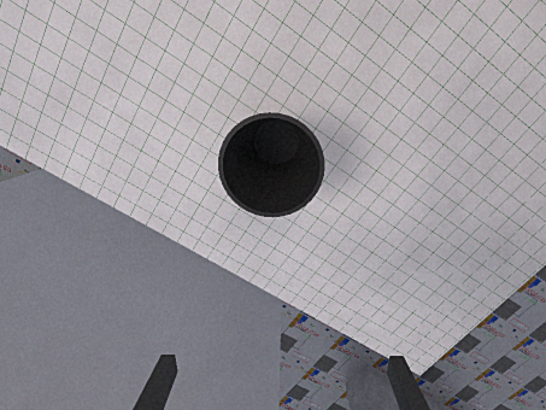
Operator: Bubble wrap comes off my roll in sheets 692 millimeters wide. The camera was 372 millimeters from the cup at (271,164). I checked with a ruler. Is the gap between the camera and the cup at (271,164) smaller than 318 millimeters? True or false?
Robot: False.
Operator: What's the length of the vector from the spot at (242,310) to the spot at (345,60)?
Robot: About 967 millimeters.
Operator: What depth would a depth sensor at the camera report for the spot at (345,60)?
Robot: About 336 millimeters.
